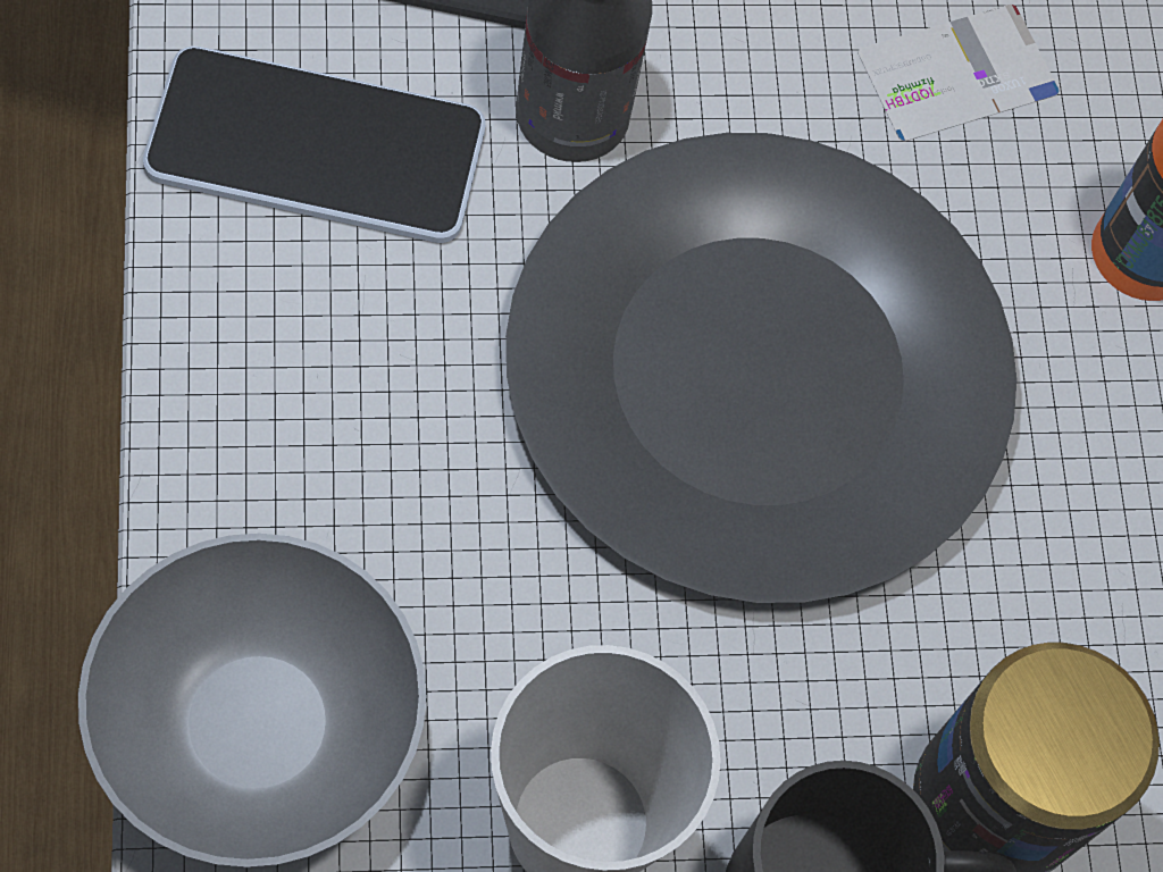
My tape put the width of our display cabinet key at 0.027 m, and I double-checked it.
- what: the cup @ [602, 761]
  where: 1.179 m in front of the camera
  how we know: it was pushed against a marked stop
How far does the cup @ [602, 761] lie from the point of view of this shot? 1.179 m
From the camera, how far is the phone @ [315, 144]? about 1.294 m
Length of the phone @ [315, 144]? about 0.177 m
